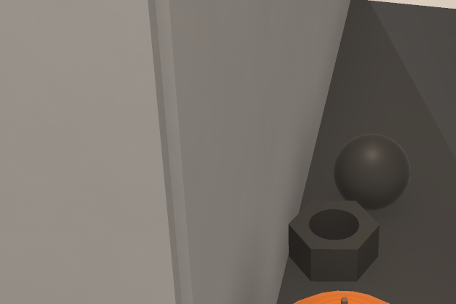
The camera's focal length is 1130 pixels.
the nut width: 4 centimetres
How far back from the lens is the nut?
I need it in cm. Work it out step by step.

Physical size = 4.0 cm (given)
Endpoints: (289, 241), (378, 241)
Size in the image = 378 − 289 = 89 px
Distance from the camera = focal length × physical size / size in the image = 1130 × 4.0 / 89 = 50.8 cm
